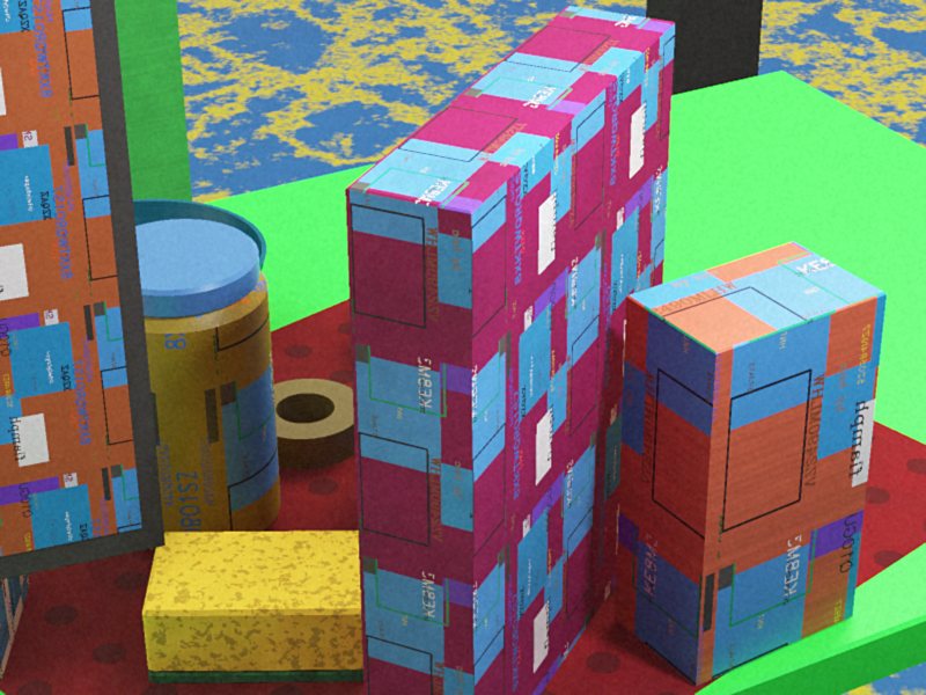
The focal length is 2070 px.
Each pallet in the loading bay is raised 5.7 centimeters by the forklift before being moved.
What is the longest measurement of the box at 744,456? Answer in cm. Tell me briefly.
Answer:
I'd put the box at 744,456 at 18.9 centimeters.
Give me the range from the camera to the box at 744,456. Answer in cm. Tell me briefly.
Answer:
It's 89.1 centimeters away.
